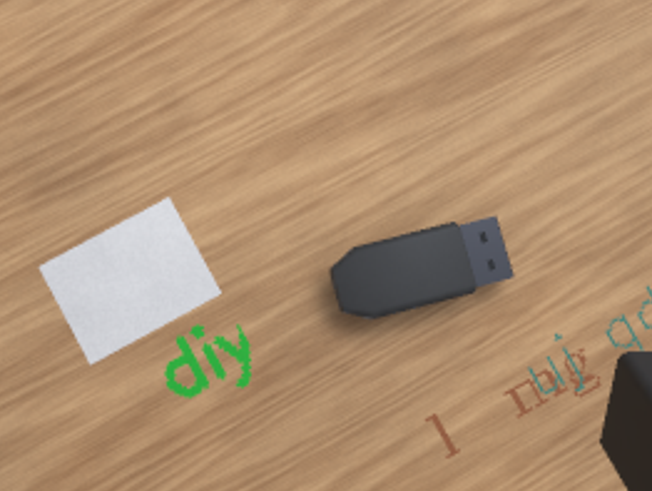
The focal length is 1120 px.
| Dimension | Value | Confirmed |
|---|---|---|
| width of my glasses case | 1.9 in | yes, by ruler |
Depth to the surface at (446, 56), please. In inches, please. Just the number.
10.3
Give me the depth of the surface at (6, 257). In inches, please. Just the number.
9.4
